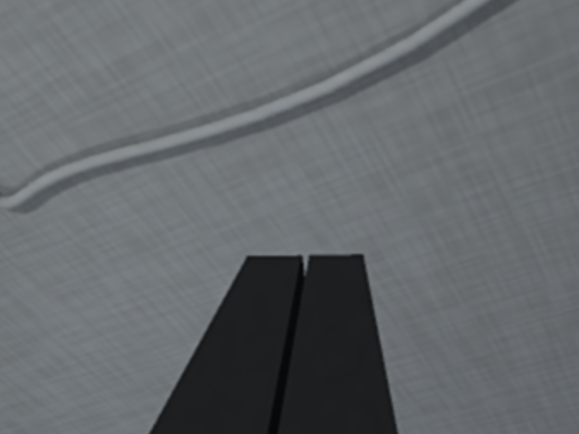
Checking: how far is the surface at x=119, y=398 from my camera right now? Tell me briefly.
Approximately 442 mm.

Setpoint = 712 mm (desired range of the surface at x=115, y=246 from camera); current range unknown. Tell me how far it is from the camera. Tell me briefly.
The camera is 364 mm from the surface at x=115, y=246.

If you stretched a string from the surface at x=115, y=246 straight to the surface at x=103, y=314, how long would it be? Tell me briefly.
It's about 52 mm.

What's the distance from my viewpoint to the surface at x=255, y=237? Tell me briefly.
Around 348 mm.

